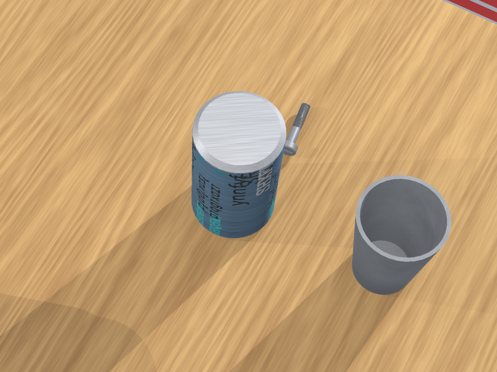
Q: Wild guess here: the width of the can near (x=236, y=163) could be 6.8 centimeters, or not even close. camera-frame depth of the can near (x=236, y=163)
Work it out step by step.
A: Physical span ≈ 6.3 cm
Edges: (192, 164), (280, 165)
Span in pixels = sqrt((280 - 192)^2 + (165 - 164)^2) = 88 px
Focal length ≈ 1090 px
Depth = focal length * physical span / span in pixels = 1090 * 6.3 / 88 = 78.0 cm
